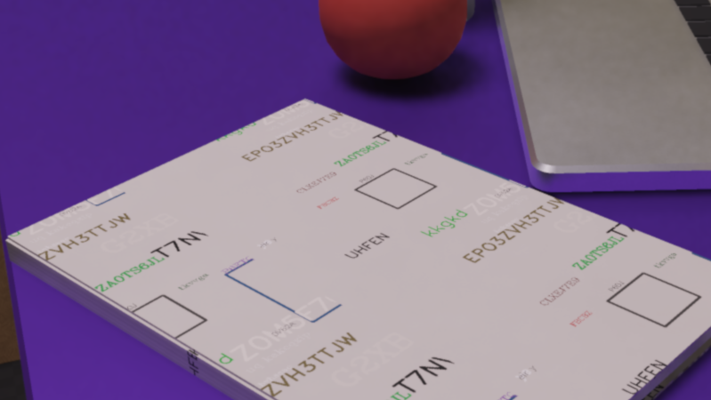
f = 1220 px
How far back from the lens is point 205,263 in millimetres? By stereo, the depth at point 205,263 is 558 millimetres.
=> 558 millimetres
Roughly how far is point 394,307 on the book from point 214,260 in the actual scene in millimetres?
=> 91 millimetres
